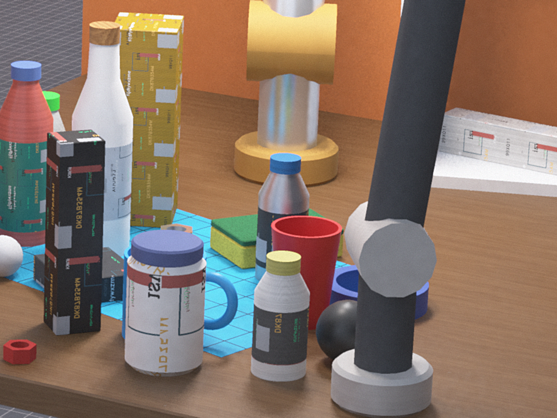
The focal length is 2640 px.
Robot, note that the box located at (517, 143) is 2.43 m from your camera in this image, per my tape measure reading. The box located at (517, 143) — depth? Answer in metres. Based on your figure, 2.43 m.
